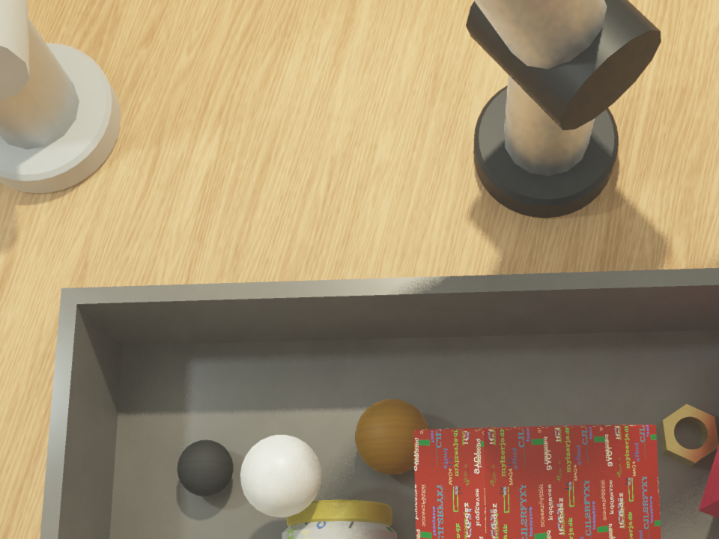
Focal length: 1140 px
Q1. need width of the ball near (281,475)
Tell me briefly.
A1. In reality, the ball near (281,475) is 2.2 in wide.

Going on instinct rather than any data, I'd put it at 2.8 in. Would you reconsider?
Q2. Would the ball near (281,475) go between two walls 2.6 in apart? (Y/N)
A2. Y

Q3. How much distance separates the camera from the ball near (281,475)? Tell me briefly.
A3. In camera coordinates, the ball near (281,475) has a depth of 30.4 in.

